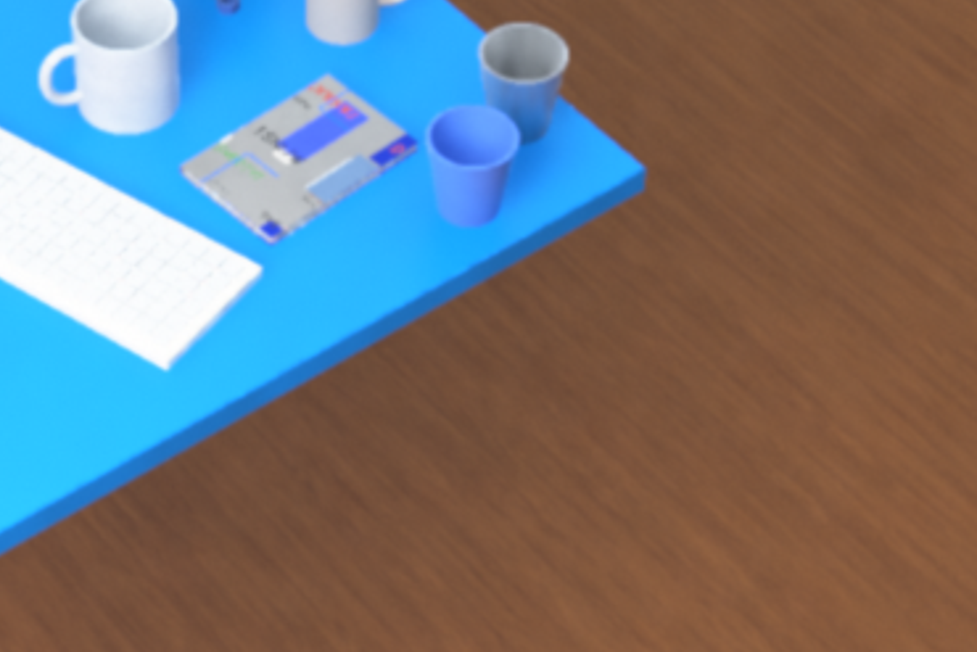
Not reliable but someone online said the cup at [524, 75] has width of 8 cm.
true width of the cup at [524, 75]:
7 cm
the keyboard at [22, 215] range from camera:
248 cm
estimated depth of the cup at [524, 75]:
258 cm
